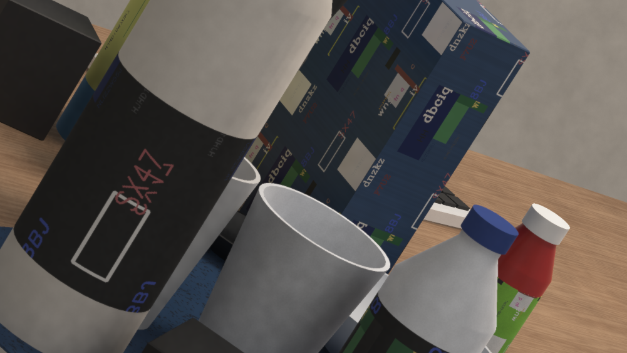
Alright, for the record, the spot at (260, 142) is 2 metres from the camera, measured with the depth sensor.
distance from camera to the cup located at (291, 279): 1.64 metres.
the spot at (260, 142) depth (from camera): 2 metres.
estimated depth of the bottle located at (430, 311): 1.59 metres.
